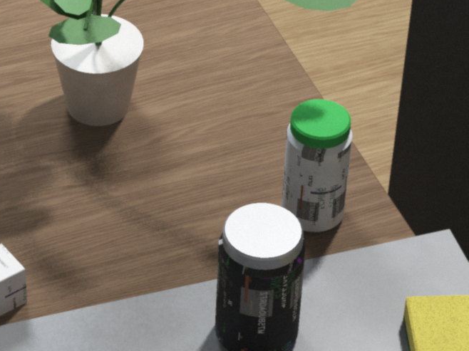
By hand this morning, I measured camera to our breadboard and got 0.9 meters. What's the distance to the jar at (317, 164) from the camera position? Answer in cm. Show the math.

Physical span ~ 5.9 cm
Edges: (284, 163), (348, 167)
Apparent span = sqrt((348 - 284)**2 + (167 - 163)**2) = 64 px
Focal length ~ 1960 px
Depth = focal length * physical span / apparent span = 1960 * 5.9 / 64 = 180.7 cm
